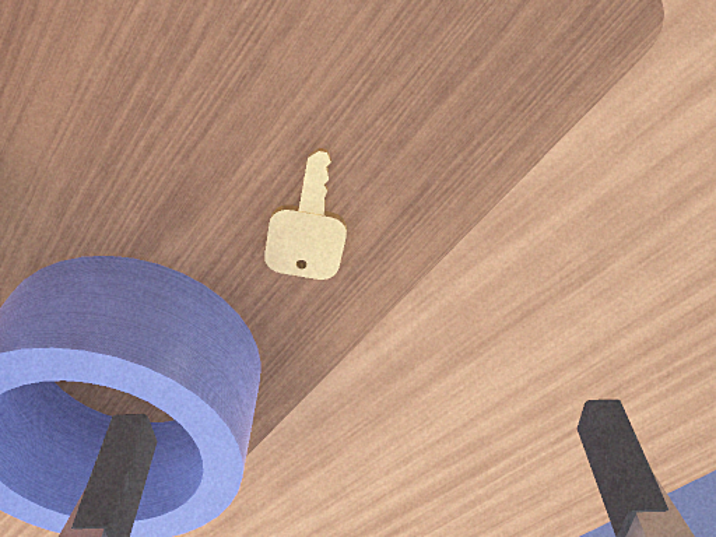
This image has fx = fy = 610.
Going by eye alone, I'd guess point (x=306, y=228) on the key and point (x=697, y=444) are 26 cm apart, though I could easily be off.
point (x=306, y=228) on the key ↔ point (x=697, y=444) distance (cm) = 20.9
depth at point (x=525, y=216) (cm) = 21
